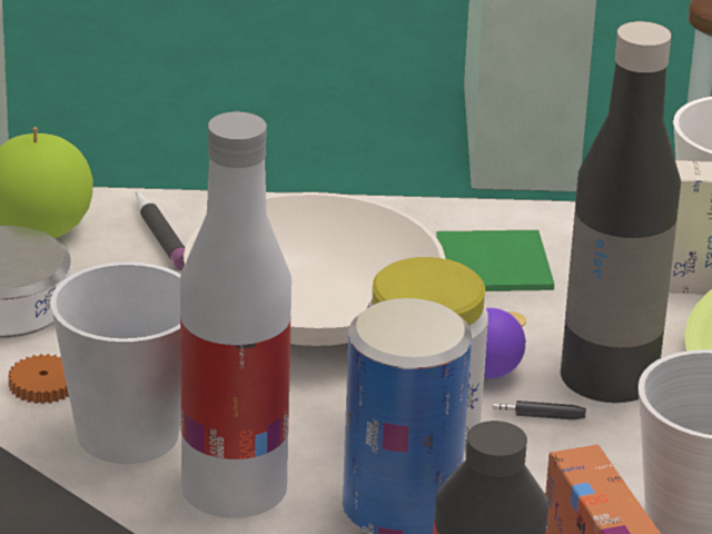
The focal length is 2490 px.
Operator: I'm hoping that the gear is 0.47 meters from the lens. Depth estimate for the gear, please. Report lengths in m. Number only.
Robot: 1.48
